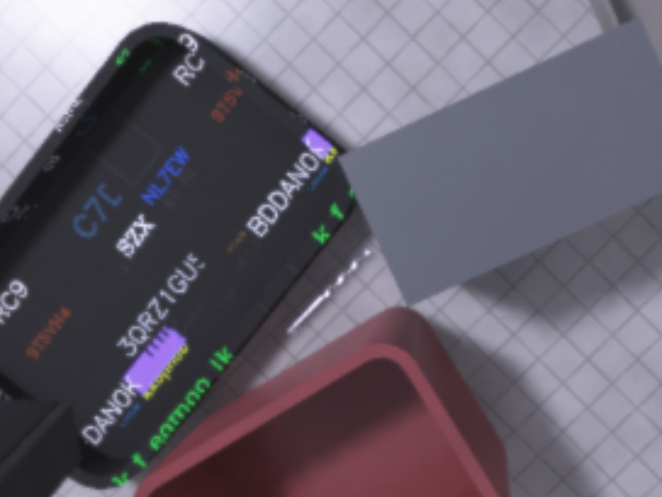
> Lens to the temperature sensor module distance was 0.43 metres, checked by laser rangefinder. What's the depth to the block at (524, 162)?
0.207 metres
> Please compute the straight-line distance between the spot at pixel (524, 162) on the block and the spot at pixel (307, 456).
0.182 metres
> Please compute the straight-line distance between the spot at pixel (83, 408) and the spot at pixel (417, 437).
0.158 metres
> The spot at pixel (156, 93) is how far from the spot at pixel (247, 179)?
0.057 metres
